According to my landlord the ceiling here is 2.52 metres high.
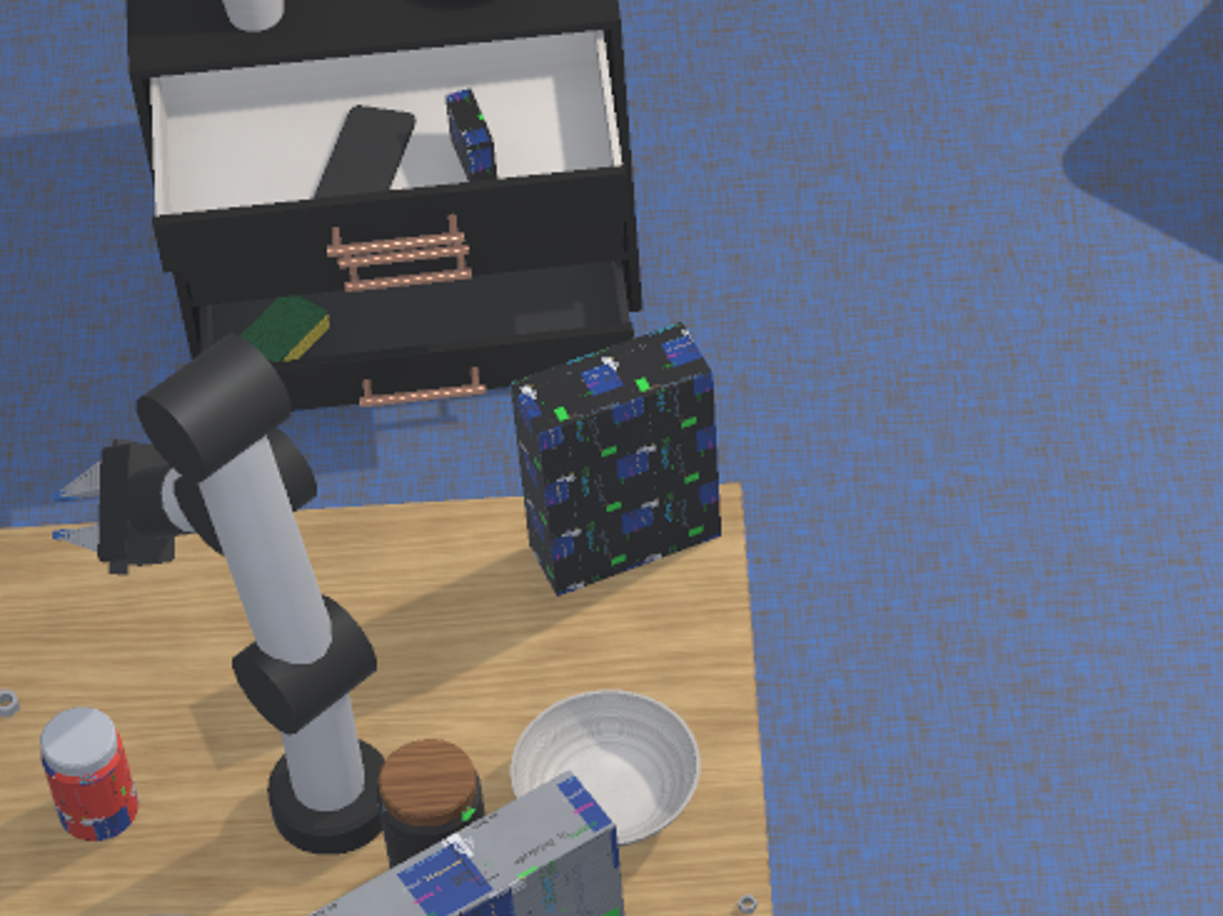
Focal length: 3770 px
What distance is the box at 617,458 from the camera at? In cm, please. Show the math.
Real span ≈ 16.3 cm
Edges: (524, 492), (715, 425)
Span in the image = √((715 - 524)² + (492 - 425)²) = 202 px
Depth = focal length × real span / span in the image = 3770 × 16.3 / 202 = 304.2 cm
